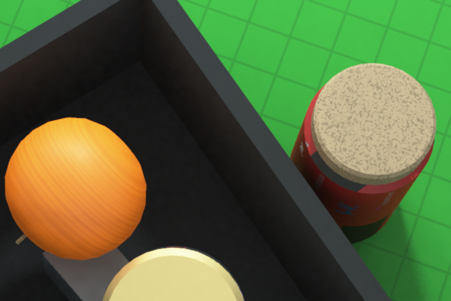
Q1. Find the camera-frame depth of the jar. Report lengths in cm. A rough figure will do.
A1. Its depth is about 79 cm.

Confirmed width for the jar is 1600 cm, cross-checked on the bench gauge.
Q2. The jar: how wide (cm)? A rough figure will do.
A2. Roughly 7 cm. The 1600 cm figure must have the wrong number or unit.

